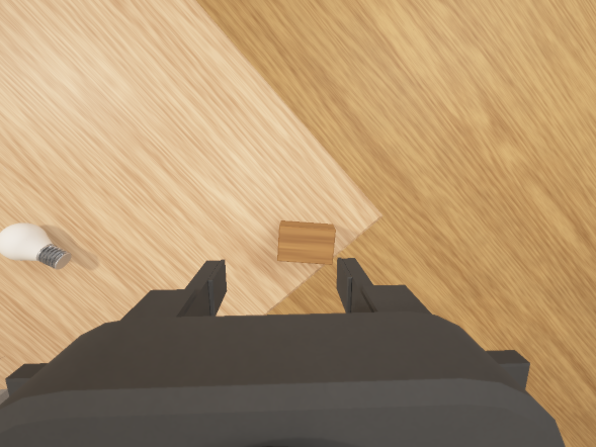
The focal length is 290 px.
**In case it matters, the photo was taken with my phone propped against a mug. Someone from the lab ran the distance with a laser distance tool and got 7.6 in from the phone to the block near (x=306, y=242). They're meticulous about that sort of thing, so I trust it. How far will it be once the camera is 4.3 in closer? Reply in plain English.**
It works out to 3.3 in.

